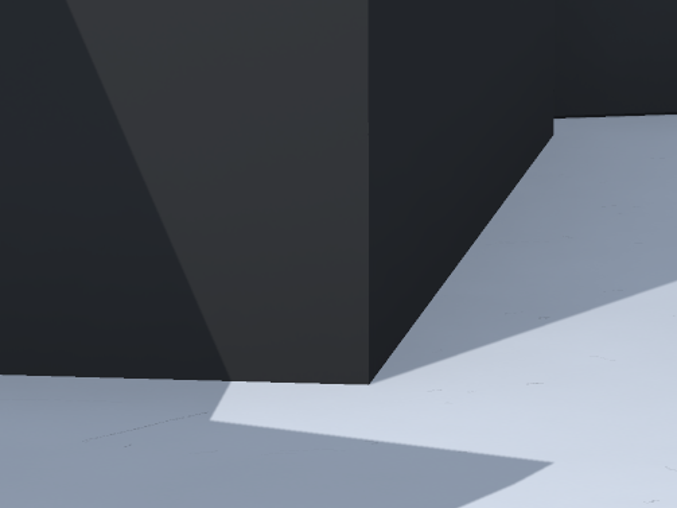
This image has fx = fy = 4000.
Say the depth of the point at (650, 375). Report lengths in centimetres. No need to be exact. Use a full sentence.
The distance between the lens and the point at (650, 375) is 68 centimeters.
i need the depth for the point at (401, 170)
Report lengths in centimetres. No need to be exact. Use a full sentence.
The depth of the point at (401, 170) is 71 centimeters.
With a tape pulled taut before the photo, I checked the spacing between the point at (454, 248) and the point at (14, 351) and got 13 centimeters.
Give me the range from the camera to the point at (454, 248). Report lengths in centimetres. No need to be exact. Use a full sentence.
The camera sees the point at (454, 248) at a depth of 80 centimeters.
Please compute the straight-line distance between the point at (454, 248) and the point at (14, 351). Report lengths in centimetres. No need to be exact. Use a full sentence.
Going straight from the point at (454, 248) to the point at (14, 351) covers 13 centimeters.
